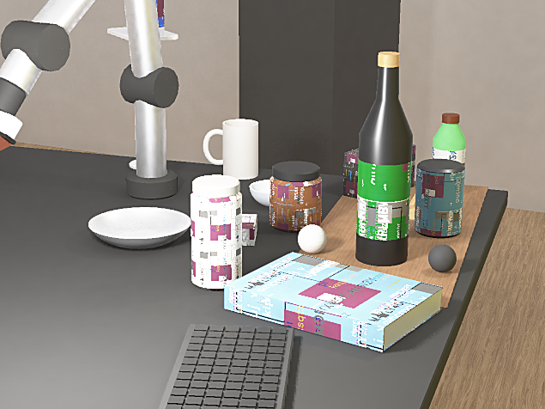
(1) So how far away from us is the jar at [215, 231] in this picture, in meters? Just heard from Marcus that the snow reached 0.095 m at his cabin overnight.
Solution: Approximately 1.47 m
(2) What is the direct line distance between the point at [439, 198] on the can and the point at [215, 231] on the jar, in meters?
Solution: Approximately 0.4 m
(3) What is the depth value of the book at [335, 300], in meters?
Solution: Approximately 1.39 m
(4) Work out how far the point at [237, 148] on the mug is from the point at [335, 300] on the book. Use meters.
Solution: Approximately 0.68 m
